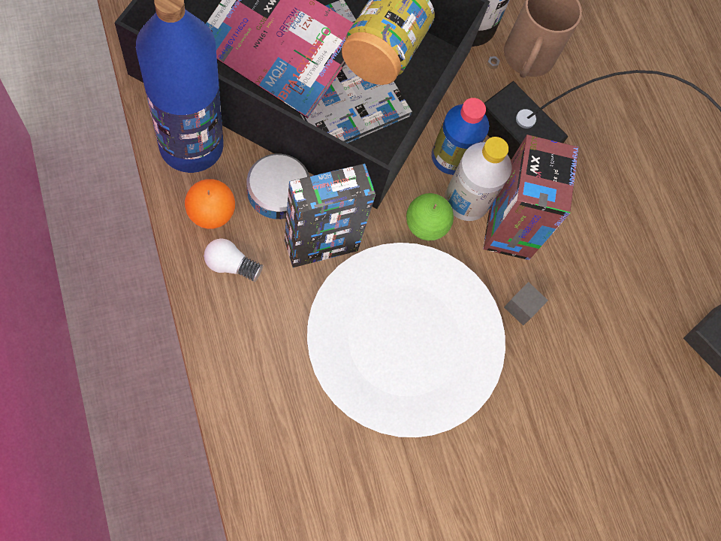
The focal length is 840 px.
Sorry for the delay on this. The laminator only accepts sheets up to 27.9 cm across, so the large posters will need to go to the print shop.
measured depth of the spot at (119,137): 181.1 cm.
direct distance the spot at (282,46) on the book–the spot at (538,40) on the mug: 35.6 cm.
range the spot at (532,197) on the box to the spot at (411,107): 28.9 cm.
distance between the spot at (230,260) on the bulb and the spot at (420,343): 26.7 cm.
